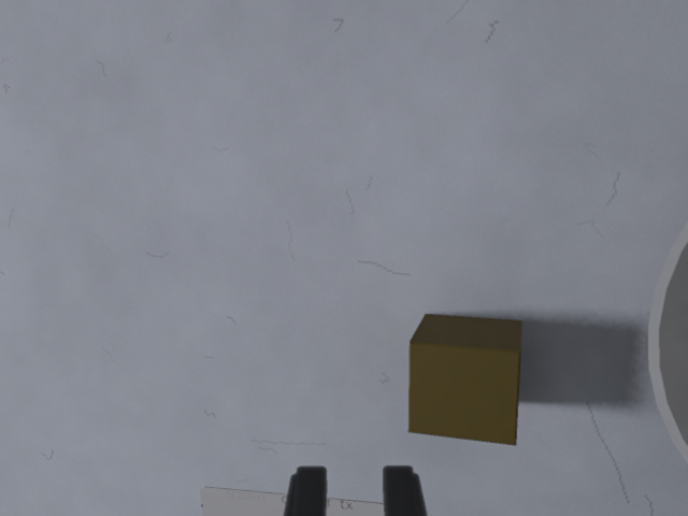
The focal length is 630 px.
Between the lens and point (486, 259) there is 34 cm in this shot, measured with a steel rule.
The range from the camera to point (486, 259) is 34 cm.
